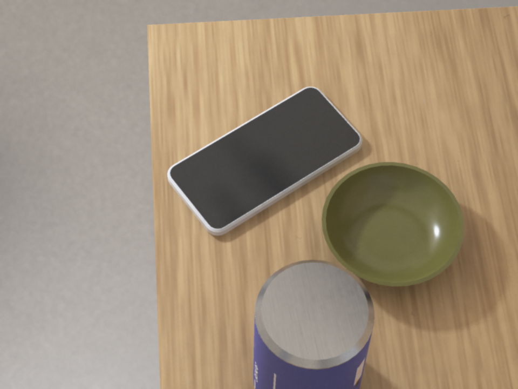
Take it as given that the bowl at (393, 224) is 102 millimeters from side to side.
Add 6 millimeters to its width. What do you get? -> 108 millimeters
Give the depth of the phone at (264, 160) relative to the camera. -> 929 millimeters
